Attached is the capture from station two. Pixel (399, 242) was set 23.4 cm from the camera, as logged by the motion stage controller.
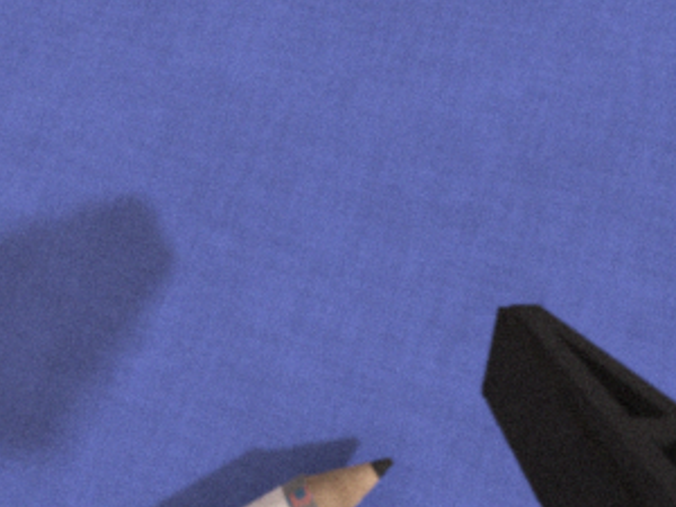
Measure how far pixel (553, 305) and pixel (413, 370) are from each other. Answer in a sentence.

I get 4.4 cm.

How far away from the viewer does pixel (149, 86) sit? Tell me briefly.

25.2 cm.

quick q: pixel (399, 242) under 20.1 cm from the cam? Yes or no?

no

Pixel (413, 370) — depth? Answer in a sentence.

The camera is 22.5 cm from pixel (413, 370).

